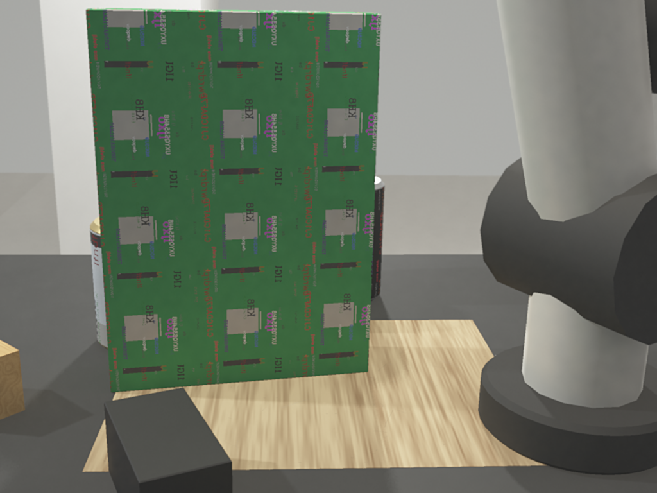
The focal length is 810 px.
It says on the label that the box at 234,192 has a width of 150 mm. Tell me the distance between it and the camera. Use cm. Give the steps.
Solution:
True size ≈ 15.0 cm (as stated)
Opposite edges: (98, 200), (375, 182)
Apparent size = √((375 − 98)² + (200 − 182)²) = 278 px
Depth = focal length × true size ÷ apparent size = 810 × 15.0 ÷ 278 = 43.7 cm
